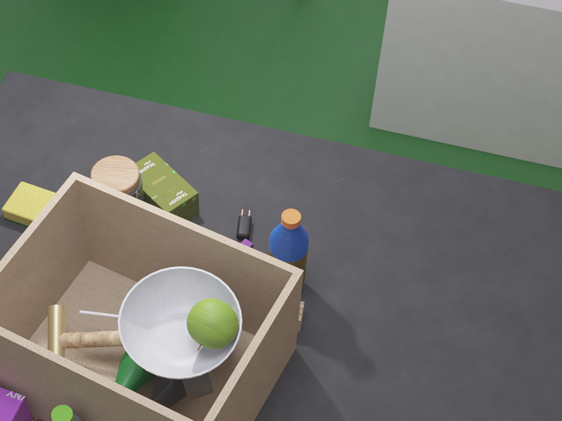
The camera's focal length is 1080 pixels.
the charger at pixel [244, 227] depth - 1.89 metres
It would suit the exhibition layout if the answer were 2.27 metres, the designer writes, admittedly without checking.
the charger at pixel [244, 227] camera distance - 1.89 metres
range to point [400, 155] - 3.09 metres
